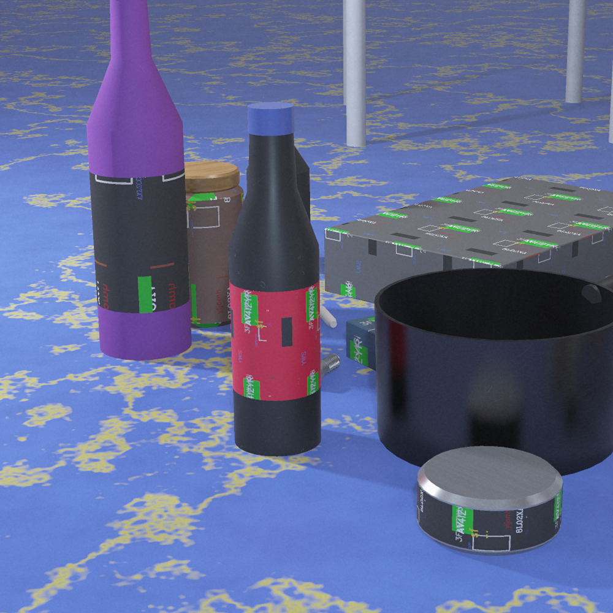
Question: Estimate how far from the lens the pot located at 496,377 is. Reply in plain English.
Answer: It's roughly 86 centimeters from the lens.

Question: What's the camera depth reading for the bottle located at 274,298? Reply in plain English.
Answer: Estimated at 89.2 centimeters.

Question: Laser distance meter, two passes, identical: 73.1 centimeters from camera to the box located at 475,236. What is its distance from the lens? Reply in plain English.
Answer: Based on your figure, 73.1 centimeters.

